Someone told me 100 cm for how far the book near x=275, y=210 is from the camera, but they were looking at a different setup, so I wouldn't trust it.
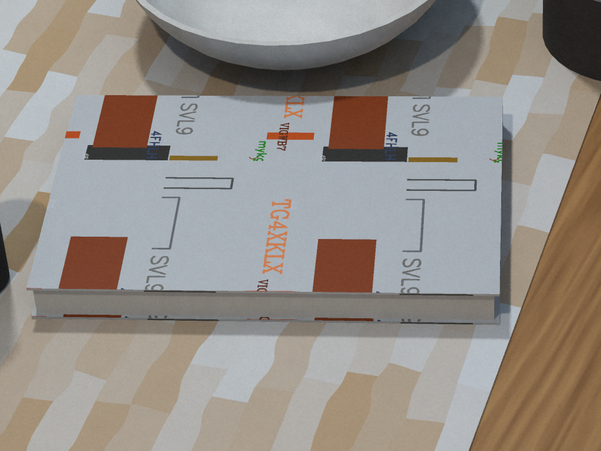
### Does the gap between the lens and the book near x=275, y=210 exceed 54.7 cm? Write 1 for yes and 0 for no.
1

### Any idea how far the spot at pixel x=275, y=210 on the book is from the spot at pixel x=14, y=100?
15.2 cm.

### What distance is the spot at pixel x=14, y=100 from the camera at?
96.1 cm.

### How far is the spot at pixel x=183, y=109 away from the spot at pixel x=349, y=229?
10.5 cm.

